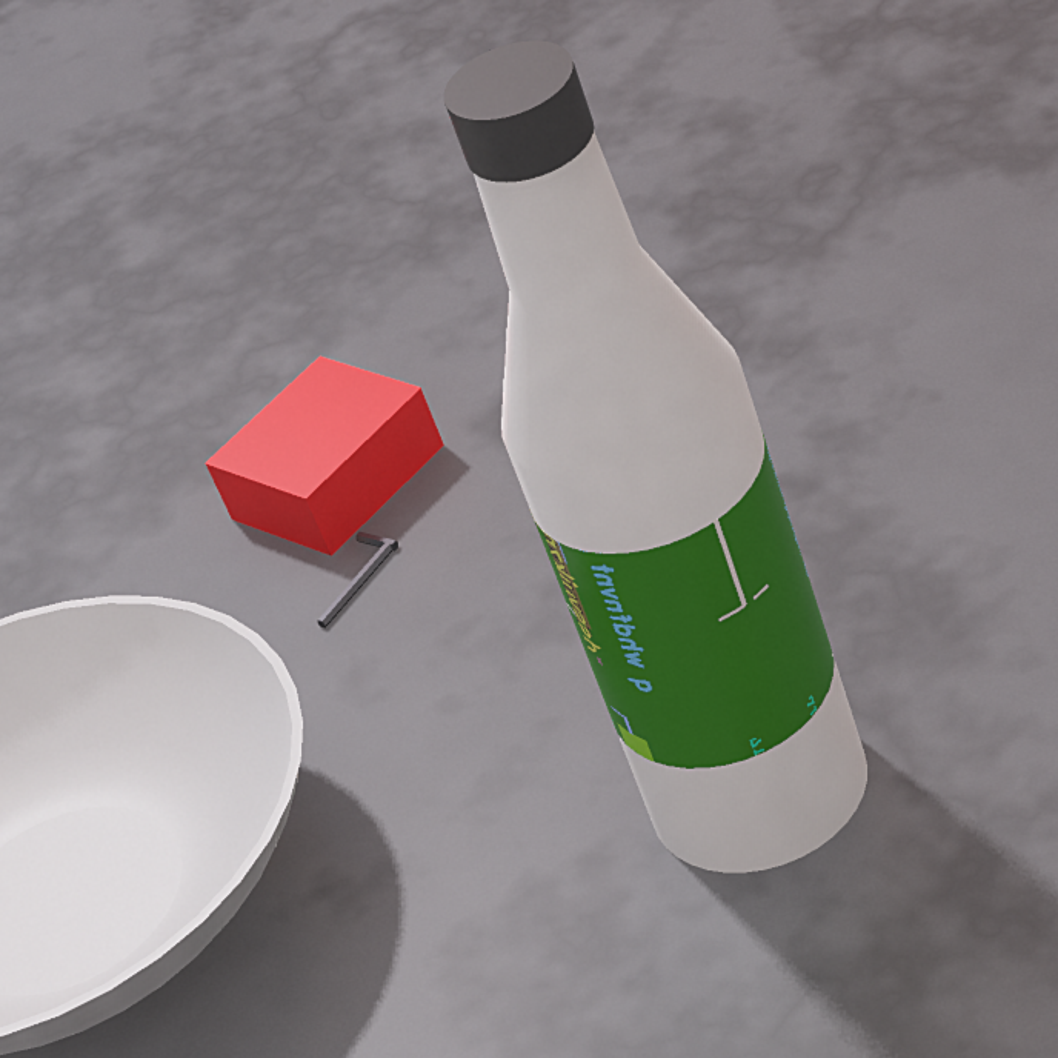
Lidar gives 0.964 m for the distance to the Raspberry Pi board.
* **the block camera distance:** 0.963 m.
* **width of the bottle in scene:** 0.059 m.
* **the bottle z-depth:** 0.736 m.
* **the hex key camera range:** 0.949 m.
